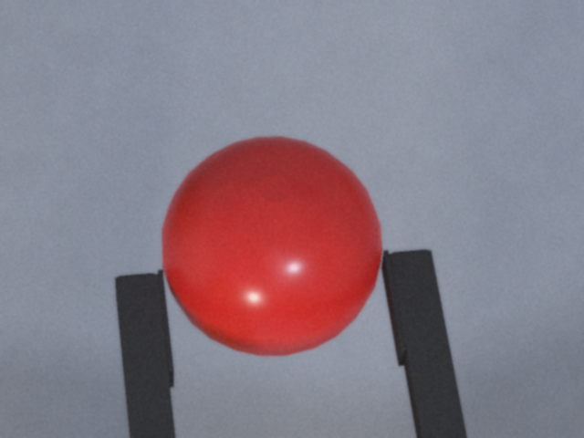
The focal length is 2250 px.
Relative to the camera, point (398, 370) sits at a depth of 1.55 metres.
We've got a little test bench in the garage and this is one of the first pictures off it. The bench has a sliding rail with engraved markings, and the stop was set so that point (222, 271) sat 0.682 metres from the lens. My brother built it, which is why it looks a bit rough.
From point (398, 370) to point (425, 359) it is 0.861 metres.
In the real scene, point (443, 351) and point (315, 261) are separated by 0.05 metres, point to point.
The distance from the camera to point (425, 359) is 0.692 metres.
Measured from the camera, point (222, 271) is 0.682 metres away.
